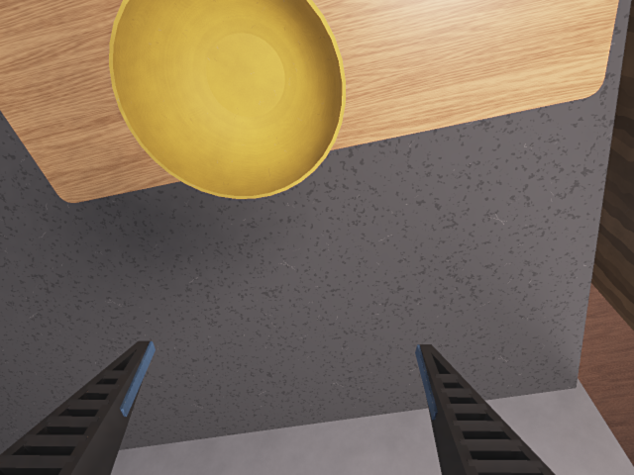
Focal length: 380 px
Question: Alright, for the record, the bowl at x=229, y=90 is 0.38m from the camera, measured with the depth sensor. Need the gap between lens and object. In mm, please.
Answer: 380 millimeters

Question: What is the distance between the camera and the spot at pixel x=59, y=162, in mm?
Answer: 434 millimeters

